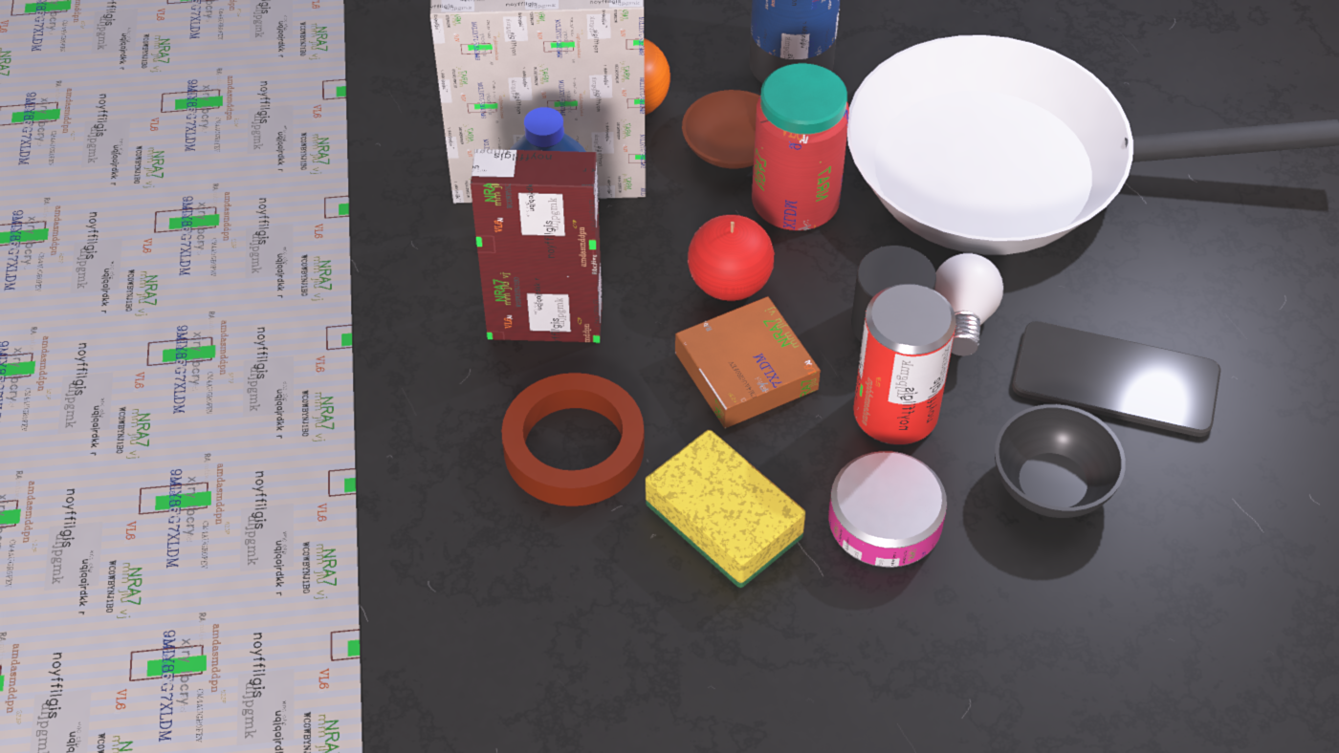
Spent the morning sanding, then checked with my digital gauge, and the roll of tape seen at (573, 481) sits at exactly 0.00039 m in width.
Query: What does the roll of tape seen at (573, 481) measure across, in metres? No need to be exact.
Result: Roughly 0.1 m. The 0.00039 m figure must have the wrong number or unit.
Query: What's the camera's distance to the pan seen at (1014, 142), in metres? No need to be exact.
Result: It's about 1.7 m away.
